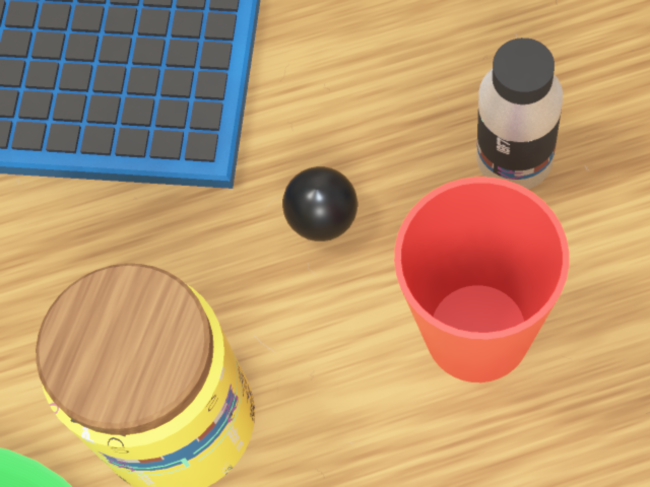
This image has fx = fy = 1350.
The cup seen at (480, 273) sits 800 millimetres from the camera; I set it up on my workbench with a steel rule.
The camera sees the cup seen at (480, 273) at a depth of 800 millimetres.
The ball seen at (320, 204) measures 44 millimetres across.
